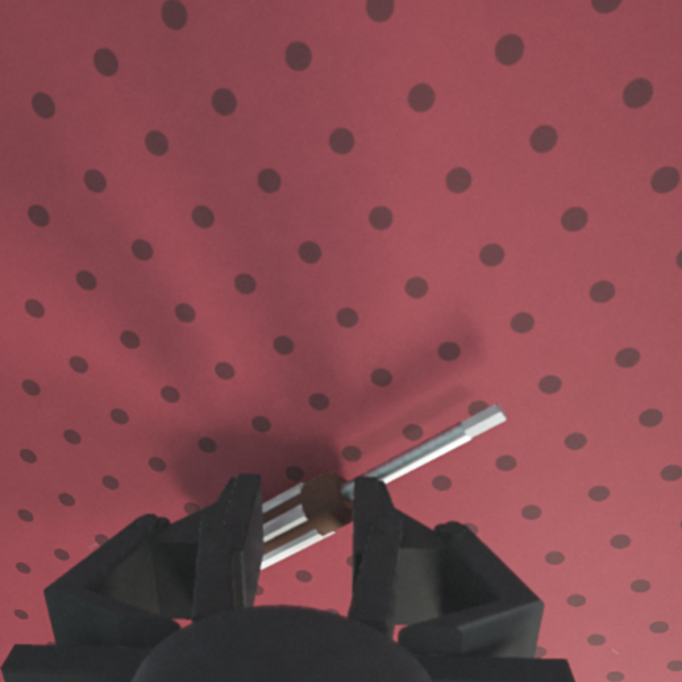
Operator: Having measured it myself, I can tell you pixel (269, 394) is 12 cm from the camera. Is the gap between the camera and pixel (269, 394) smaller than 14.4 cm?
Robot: Yep.
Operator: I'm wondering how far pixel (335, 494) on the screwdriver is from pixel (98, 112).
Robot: 8.1 cm.
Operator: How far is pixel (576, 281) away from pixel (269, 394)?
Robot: 6.1 cm.
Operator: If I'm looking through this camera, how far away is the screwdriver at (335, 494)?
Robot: 11.8 cm.
